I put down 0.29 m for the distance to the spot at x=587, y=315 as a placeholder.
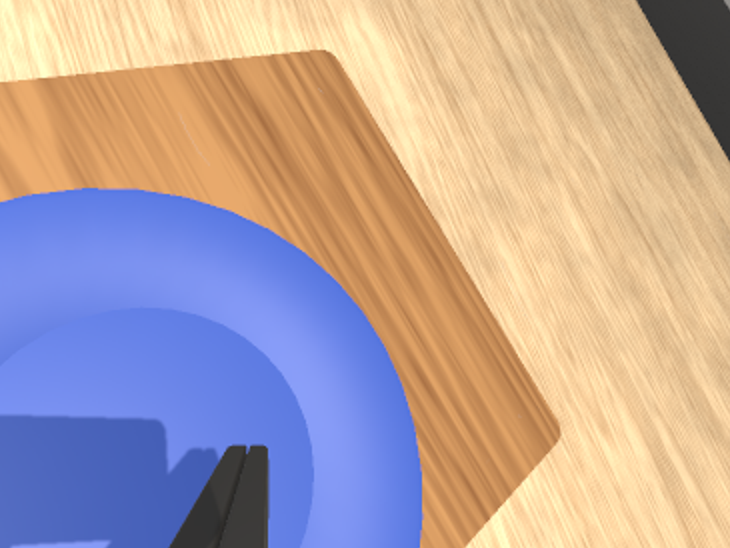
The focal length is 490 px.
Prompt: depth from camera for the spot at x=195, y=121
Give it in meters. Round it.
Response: 0.24 m

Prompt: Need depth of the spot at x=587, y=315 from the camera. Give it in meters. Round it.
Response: 0.34 m

